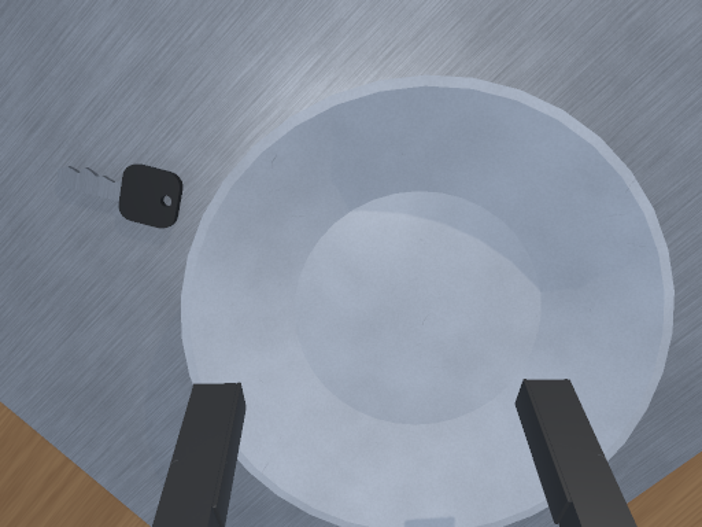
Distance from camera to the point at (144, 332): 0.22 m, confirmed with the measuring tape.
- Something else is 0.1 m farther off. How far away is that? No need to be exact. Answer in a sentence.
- It works out to 0.32 m.
